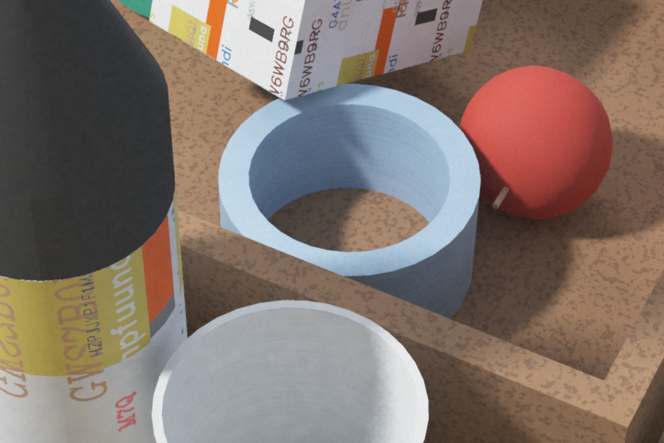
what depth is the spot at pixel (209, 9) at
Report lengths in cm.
78
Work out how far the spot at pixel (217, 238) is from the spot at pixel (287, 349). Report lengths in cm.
6.1
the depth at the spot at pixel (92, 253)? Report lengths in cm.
58.7
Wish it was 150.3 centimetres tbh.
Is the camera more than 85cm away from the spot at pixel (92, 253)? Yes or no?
No
